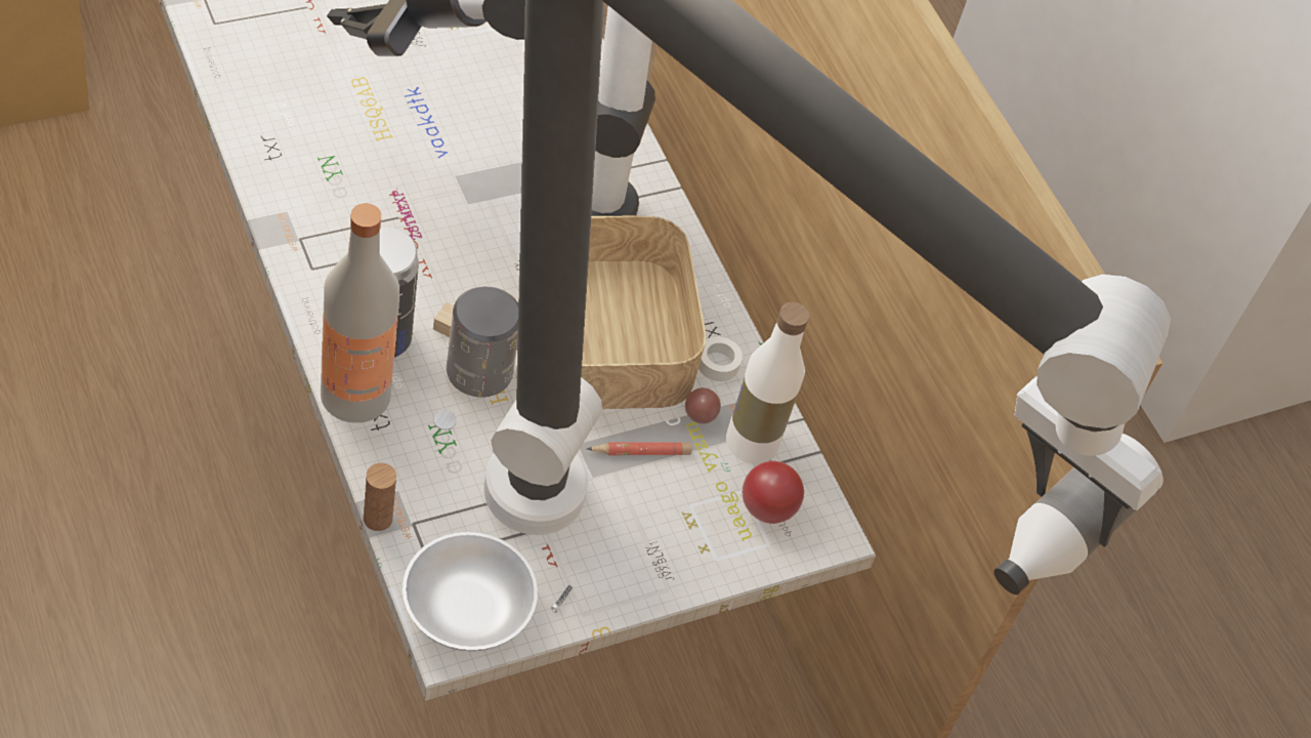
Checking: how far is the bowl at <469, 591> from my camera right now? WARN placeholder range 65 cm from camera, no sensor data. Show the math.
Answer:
True size ≈ 13.4 cm
Edges: (404, 584), (536, 599)
Size in pixels = sqrt((536 - 404)^2 + (599 - 584)^2) = 133 px
Focal length ≈ 2110 px
Depth = focal length * true size / size in pixels = 2110 * 13.4 / 133 = 212.6 cm
